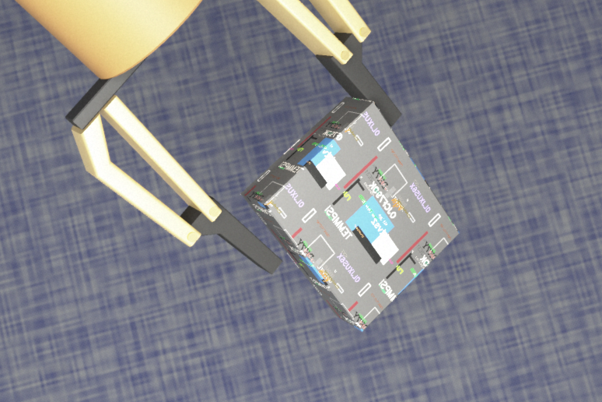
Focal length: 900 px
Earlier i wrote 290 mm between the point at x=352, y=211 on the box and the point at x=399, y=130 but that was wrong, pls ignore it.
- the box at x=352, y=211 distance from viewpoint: 438 mm
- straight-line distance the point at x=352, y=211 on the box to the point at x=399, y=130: 343 mm
